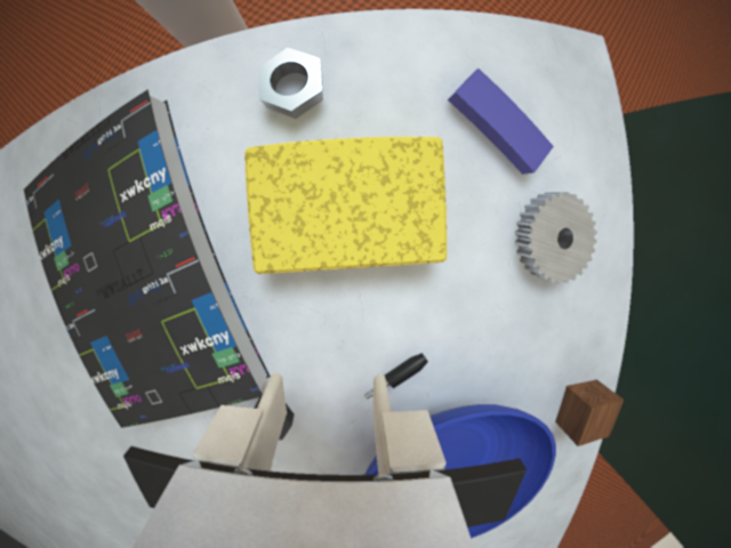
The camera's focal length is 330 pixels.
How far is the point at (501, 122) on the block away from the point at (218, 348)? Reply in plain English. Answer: From the point at (501, 122) on the block to the point at (218, 348) it is 19.8 cm.
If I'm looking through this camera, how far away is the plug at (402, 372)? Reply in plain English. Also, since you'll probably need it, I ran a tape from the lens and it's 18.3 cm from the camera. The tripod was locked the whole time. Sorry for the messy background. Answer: The camera is separated from the plug at (402, 372) by 18.3 cm.
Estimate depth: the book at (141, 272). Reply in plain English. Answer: The camera is separated from the book at (141, 272) by 14.7 cm.
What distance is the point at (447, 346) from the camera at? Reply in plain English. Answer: The z-distance from the camera to the point at (447, 346) is 19.2 cm.
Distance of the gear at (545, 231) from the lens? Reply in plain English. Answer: The distance from the camera to the gear at (545, 231) is 16.4 cm.
